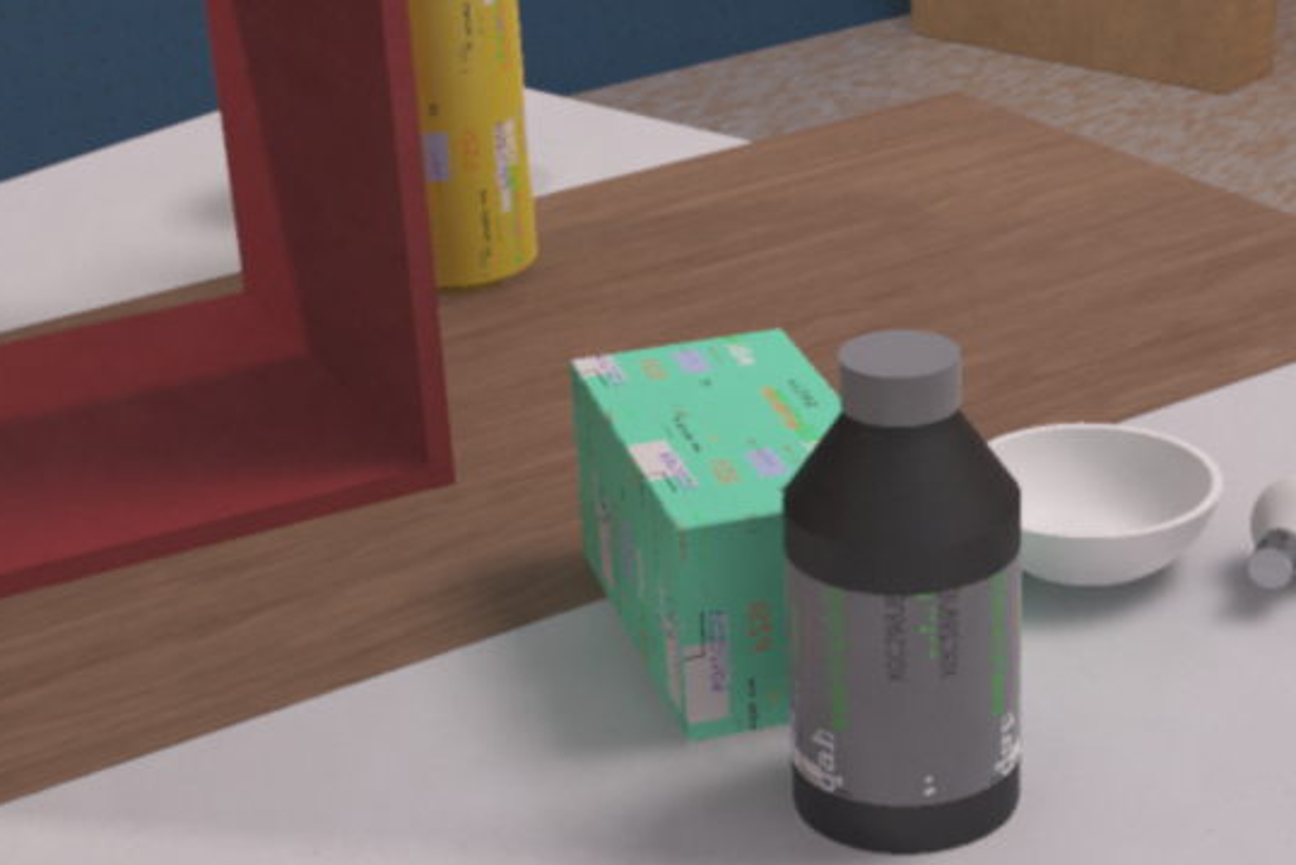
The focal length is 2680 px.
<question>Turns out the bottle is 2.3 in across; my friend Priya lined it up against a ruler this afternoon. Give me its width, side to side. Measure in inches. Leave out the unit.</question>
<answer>2.3</answer>
